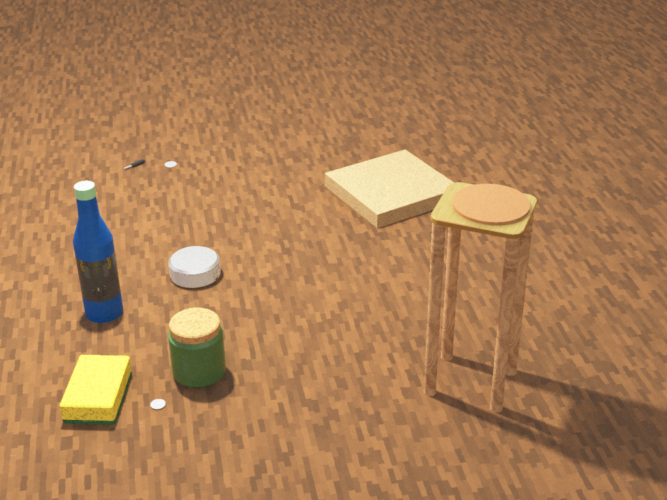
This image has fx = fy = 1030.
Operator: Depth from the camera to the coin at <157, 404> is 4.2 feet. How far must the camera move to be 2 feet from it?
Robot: That comes to 2.2 feet.
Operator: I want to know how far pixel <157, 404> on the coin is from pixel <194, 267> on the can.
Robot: It comes to 0.9 feet.
